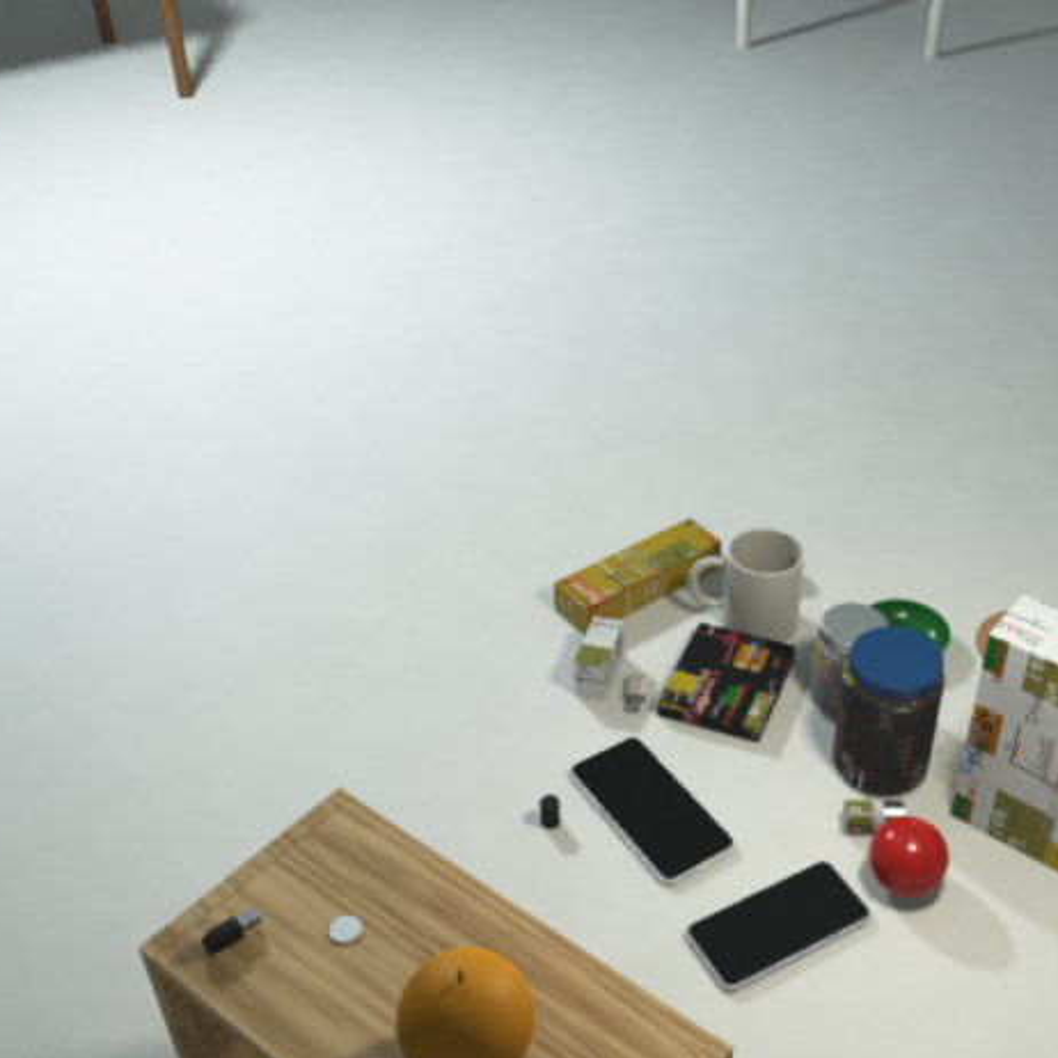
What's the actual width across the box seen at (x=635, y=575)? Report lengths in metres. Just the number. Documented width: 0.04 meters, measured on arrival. 0.04
